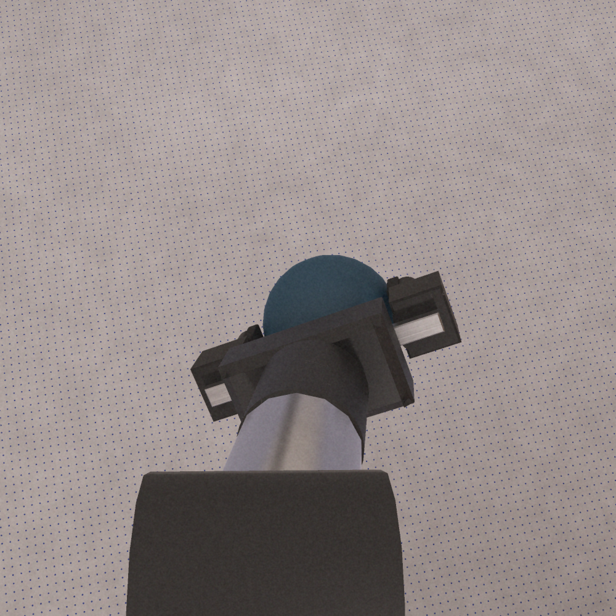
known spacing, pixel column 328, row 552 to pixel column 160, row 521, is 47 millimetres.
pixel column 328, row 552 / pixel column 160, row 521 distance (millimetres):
47
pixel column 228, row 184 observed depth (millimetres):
1831
